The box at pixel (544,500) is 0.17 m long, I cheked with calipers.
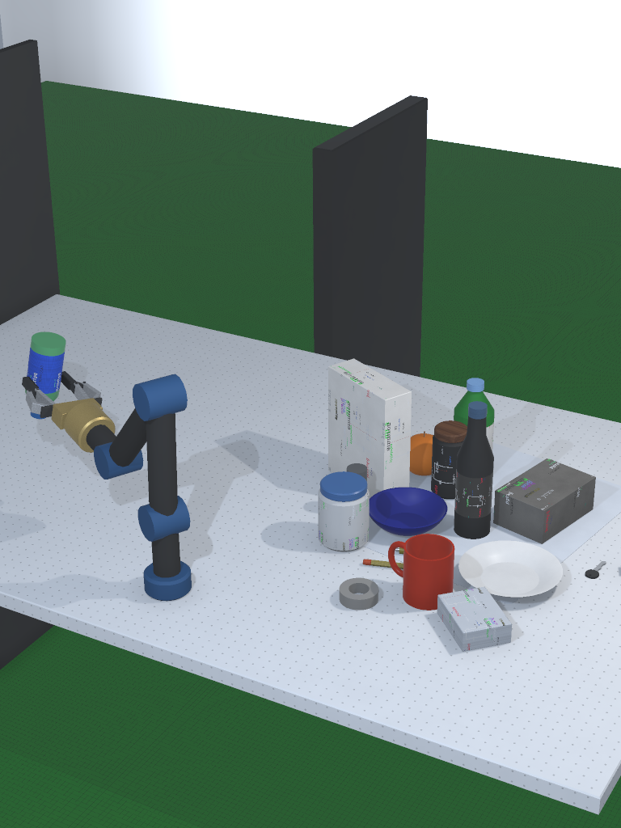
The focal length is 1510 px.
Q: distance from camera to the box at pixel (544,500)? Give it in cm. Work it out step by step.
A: Physical span ~ 17.0 cm (your figure)
Edges: (503, 527), (583, 472)
Apparent span = sqrt((583 - 503)**2 + (527 - 472)**2) = 97 px
Distance from the camera = focal length * physical span / apparent span = 1510 * 17.0 / 97 = 264.6 cm
